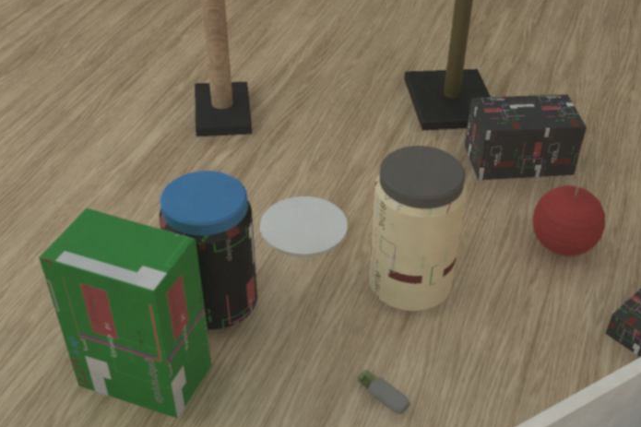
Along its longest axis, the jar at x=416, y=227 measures 159 mm.
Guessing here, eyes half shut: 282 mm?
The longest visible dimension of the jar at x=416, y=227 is 159 mm.
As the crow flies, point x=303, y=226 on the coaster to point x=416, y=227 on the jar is 194 mm.
